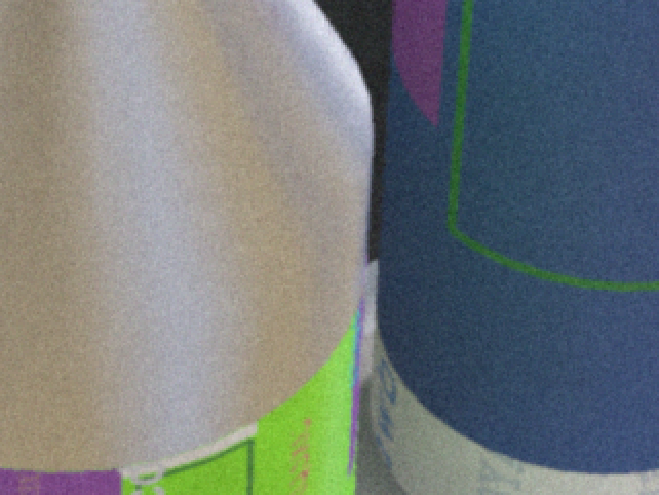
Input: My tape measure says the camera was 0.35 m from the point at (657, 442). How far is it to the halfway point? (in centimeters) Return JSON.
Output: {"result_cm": 17.5}
